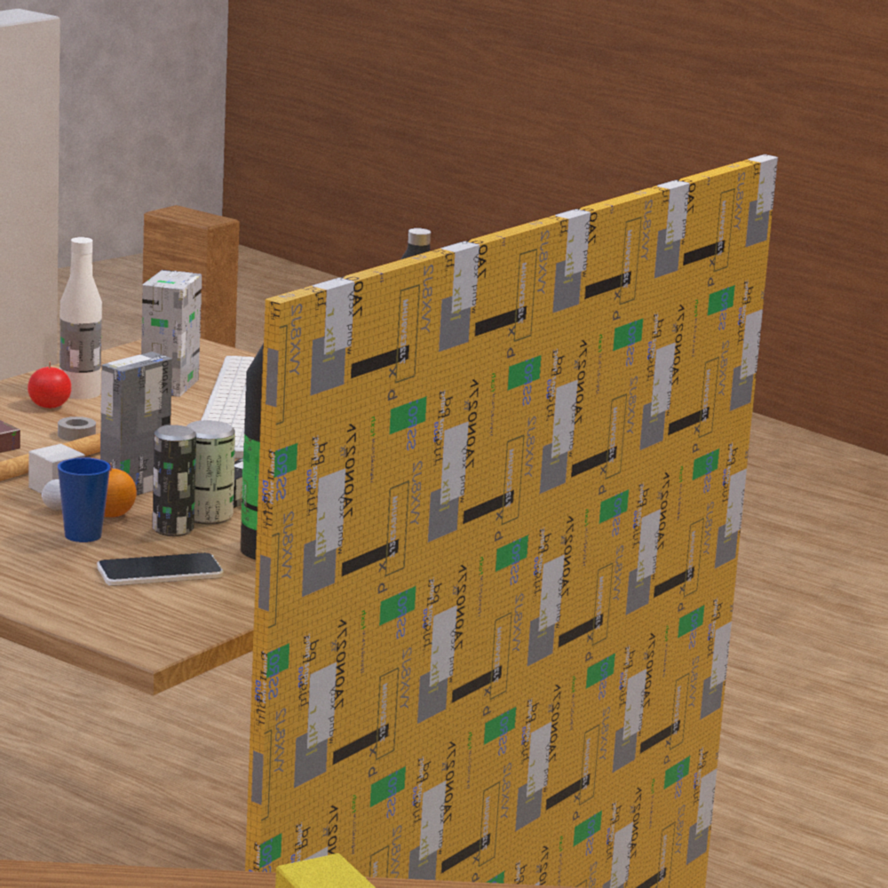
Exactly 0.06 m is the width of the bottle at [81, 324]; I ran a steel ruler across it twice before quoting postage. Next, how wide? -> It's 0.06 m, as stated.
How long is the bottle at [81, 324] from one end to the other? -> 0.24 m.
